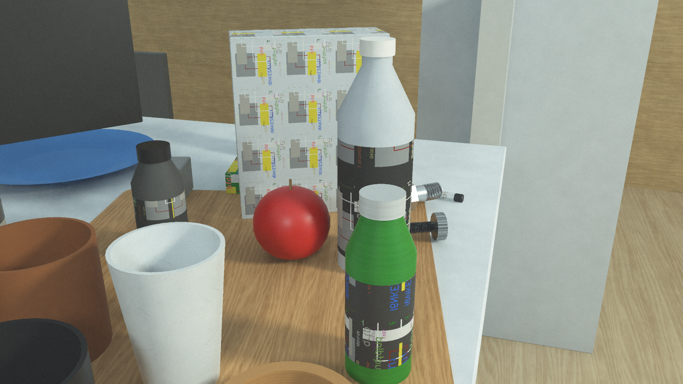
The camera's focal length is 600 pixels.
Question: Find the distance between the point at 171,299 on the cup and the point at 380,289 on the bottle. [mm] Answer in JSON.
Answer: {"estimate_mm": 128}

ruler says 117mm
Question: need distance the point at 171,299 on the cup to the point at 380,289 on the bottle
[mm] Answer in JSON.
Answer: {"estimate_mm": 117}

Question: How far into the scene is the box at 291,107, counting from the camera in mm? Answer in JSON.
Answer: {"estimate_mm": 576}

